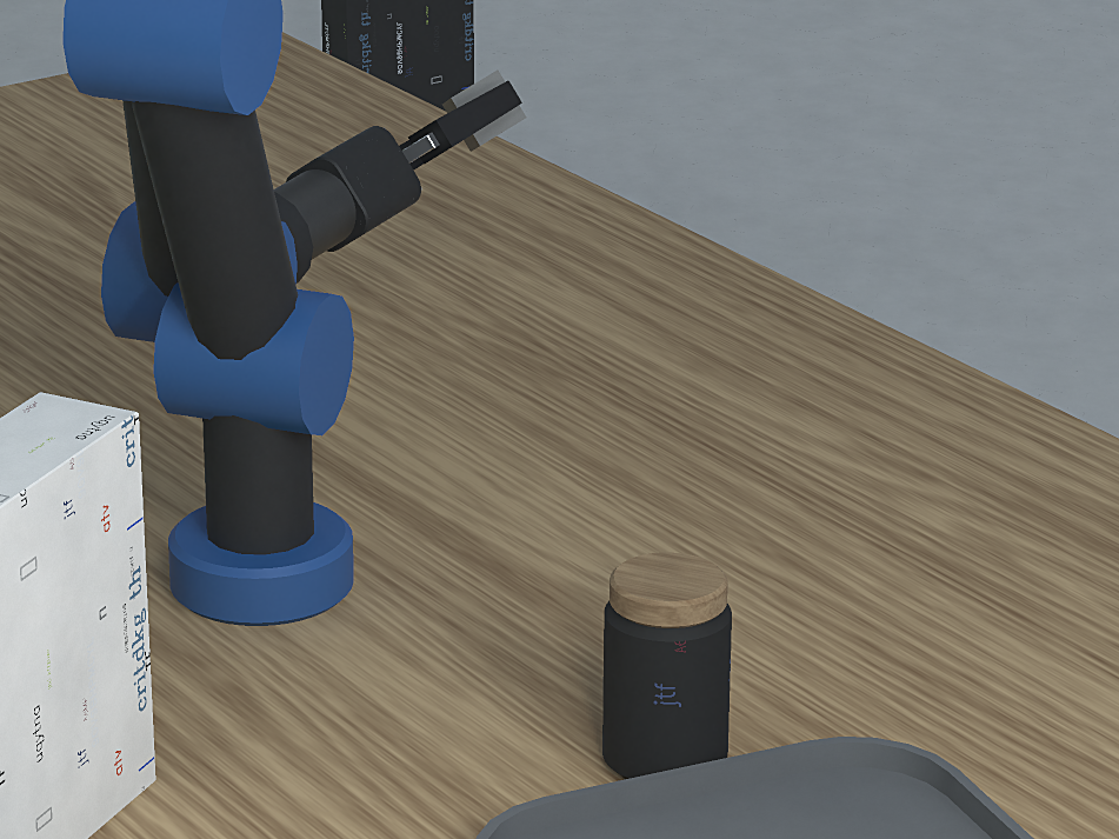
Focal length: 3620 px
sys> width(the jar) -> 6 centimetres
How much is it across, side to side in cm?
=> 6
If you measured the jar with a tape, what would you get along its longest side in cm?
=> 10
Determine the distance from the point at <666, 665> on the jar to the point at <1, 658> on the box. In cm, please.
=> 32
